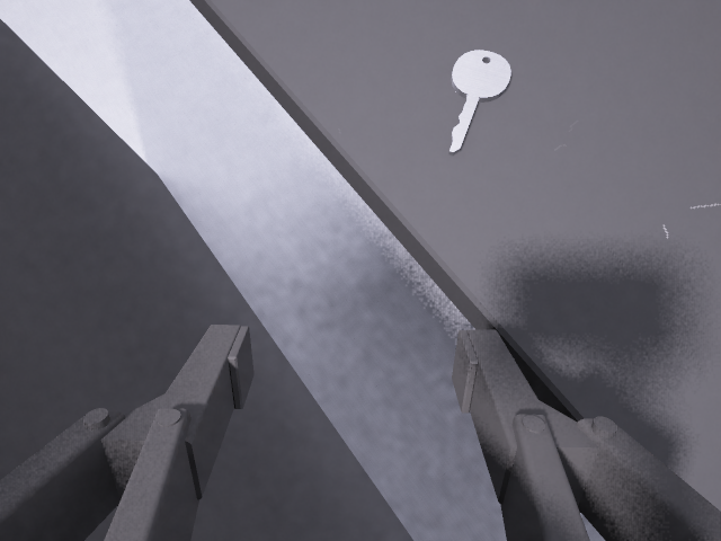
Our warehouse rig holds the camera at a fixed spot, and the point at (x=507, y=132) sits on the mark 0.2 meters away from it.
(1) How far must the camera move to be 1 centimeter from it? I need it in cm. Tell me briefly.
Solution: That would be 19 centimeters.
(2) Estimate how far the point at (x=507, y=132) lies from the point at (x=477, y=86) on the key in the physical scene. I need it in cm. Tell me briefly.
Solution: 2.6 centimeters
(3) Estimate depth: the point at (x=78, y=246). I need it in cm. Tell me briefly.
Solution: Depth: 34.8 centimeters.
